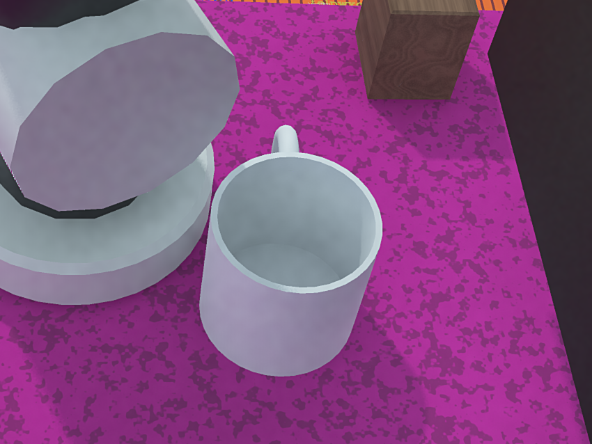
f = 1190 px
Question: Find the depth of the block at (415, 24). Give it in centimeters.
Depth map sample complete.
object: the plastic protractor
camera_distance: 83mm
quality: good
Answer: 64.2 cm

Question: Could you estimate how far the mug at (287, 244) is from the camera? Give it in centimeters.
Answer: 61.8 cm

